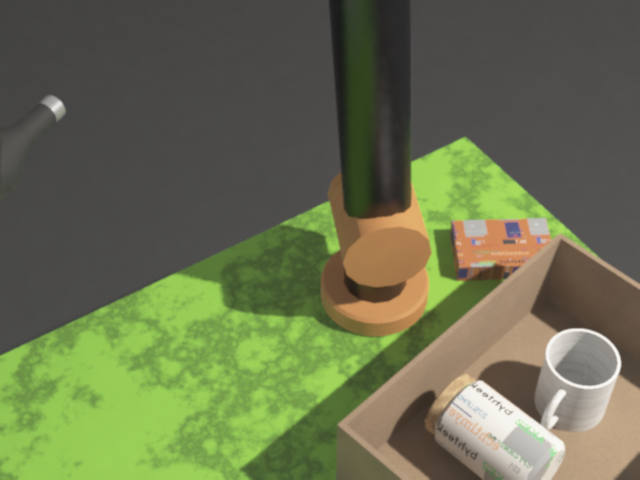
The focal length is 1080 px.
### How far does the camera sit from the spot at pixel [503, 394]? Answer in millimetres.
1334 mm

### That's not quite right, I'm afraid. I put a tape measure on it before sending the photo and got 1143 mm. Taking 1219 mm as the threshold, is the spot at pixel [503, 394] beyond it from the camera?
no

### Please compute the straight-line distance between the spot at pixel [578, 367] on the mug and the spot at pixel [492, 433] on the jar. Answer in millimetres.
169 mm

